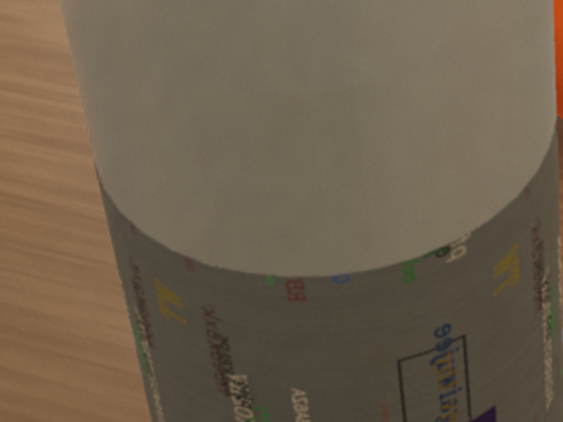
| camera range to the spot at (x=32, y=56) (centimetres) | 61.1 |
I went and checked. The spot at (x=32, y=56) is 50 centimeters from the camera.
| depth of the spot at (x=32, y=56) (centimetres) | 50 |
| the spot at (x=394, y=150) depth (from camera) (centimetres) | 24.6 |
